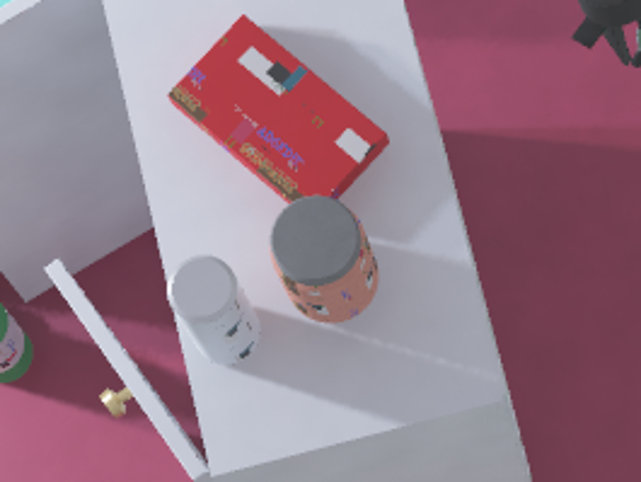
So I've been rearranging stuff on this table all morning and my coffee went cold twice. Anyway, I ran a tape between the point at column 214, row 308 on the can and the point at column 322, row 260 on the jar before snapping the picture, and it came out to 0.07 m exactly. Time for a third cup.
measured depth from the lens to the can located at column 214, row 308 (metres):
1.82
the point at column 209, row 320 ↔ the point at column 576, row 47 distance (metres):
0.71
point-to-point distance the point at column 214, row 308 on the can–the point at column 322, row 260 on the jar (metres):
0.07
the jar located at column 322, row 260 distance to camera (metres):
1.84
